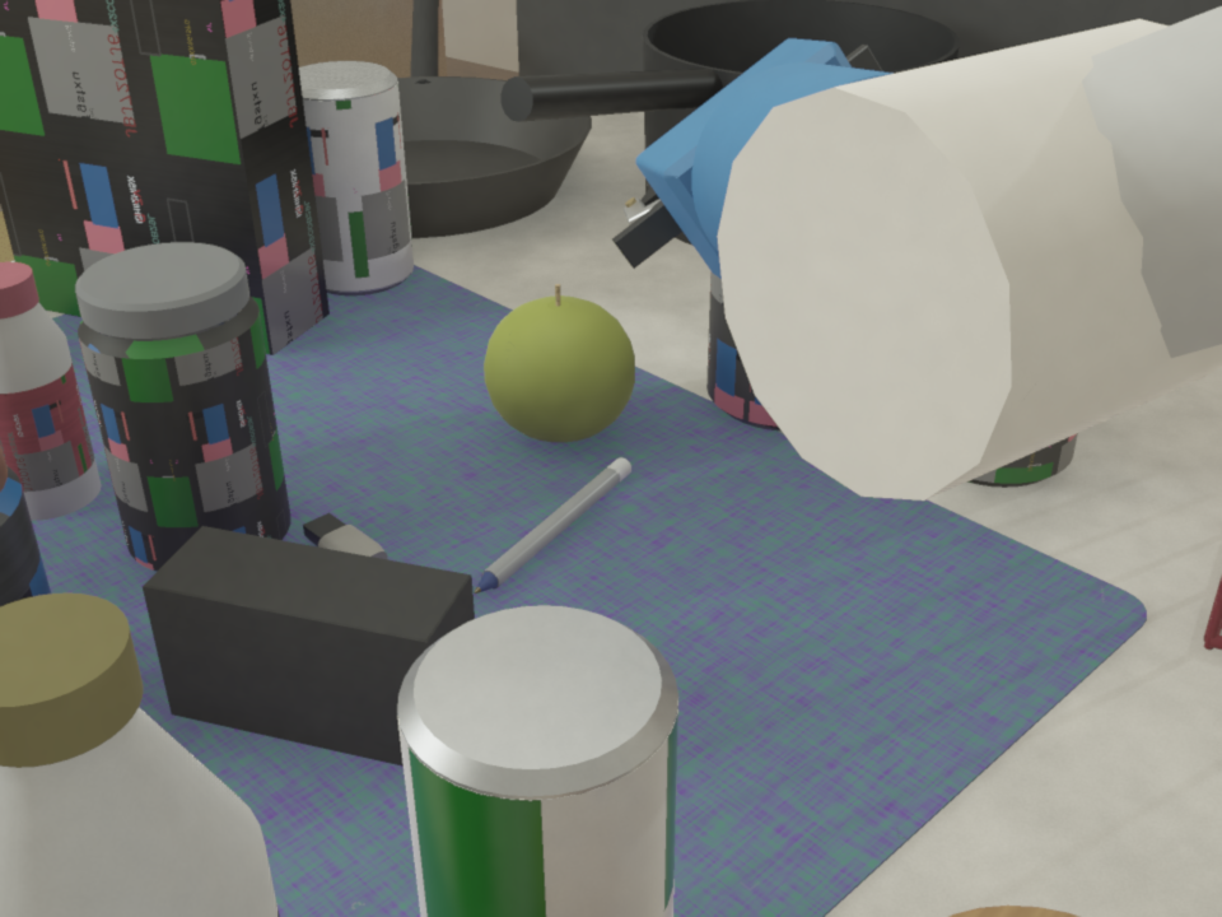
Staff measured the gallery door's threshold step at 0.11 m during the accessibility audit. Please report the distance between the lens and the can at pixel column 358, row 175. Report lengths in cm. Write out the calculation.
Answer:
Actual size ≈ 13.2 cm
Opposite edges: (346, 61), (375, 292)
Apparent size = sqrt((375 - 346)^2 + (292 - 61)^2) = 233 px
Focal length ≈ 1360 px
Depth = focal length * actual size / apparent size = 1360 * 13.2 / 233 = 77.0 cm
